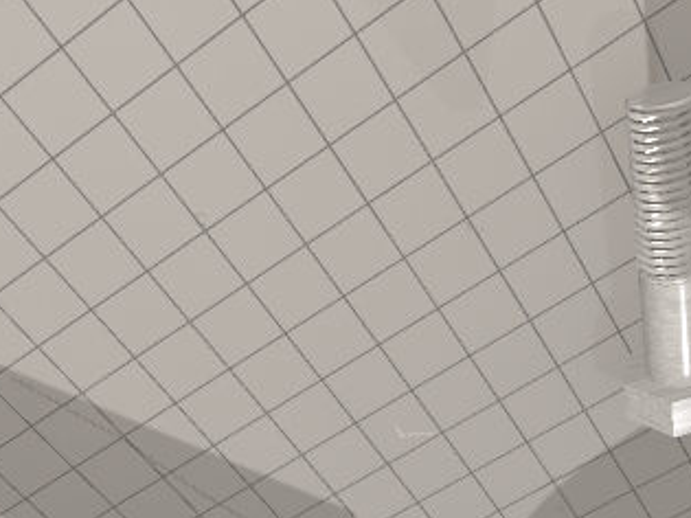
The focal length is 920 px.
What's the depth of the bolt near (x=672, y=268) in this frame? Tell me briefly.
Maybe 4.8 inches.

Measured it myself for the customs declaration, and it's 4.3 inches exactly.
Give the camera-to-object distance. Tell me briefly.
The depth is 4.3 inches.

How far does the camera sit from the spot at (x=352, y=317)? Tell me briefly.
4.5 inches.

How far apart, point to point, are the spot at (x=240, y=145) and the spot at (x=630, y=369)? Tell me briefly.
I get 2.2 inches.

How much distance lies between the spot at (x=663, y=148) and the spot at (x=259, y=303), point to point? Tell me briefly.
I get 1.8 inches.

